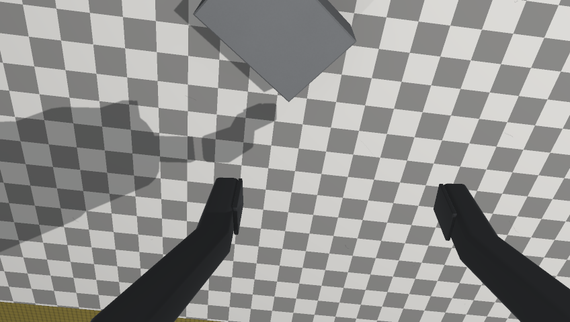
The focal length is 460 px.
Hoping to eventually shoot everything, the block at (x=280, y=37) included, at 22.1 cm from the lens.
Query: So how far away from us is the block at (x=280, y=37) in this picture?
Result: 24 cm
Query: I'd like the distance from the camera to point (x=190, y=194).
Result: 33.5 cm
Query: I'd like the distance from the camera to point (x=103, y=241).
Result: 36.2 cm
